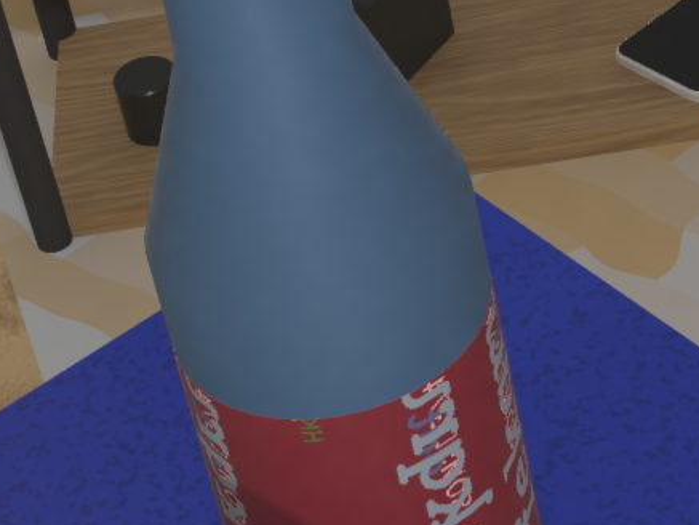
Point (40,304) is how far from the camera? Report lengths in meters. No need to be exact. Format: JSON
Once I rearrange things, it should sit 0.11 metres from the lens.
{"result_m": 1.96}
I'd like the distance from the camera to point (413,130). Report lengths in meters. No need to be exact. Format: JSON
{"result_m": 0.59}
